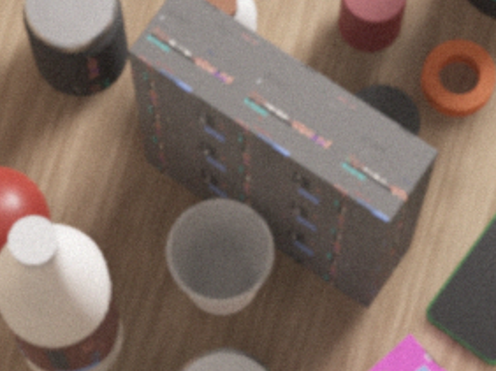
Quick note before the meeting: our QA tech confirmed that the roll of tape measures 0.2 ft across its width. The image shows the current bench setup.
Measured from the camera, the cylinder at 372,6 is 6 ft away.
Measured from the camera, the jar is 5.8 ft away.
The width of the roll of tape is 0.2 ft.
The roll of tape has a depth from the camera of 6.2 ft.
